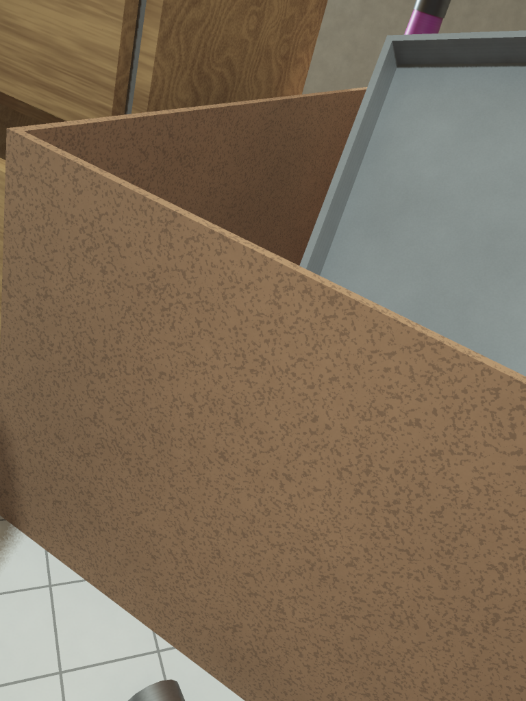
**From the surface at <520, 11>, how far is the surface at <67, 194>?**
I'd say 355.4 centimetres.

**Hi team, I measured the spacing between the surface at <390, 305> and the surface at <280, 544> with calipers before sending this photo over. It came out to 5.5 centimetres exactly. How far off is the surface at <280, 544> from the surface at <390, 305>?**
5.5 centimetres

